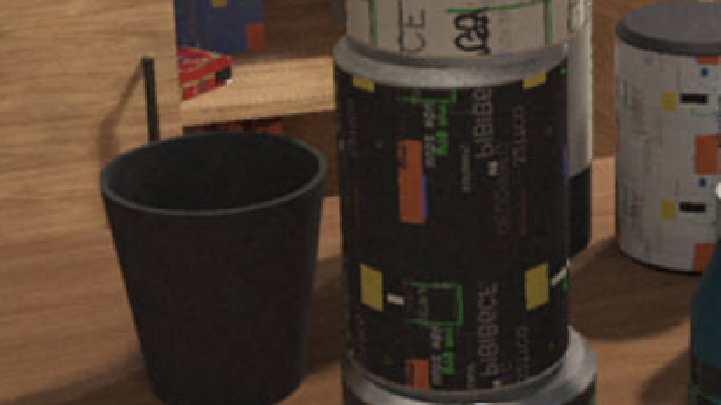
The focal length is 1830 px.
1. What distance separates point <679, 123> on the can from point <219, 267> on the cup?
0.228 m
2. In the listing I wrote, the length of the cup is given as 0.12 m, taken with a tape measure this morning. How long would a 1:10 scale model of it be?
0.012 m
